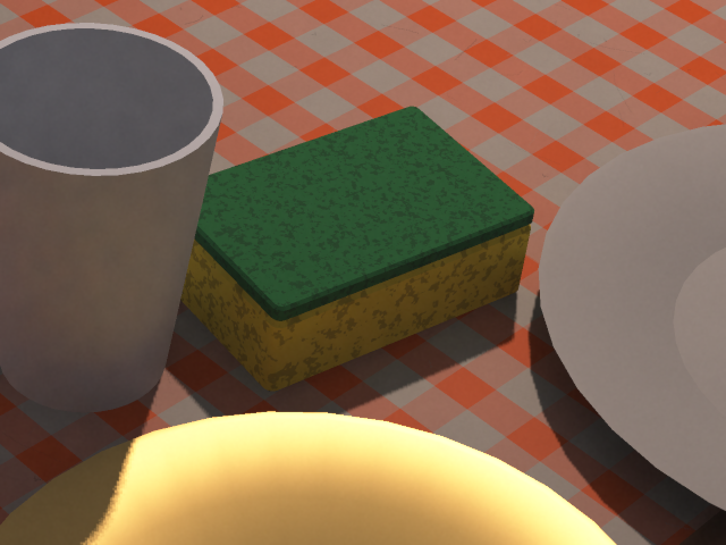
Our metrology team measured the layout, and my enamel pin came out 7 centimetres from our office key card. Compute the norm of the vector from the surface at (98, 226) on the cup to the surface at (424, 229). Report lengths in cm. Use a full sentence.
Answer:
The segment joining the surface at (98, 226) on the cup and the surface at (424, 229) has a length of 13 centimetres.
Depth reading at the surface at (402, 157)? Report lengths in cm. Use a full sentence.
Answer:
The surface at (402, 157) has a depth from the camera of 71 centimetres.
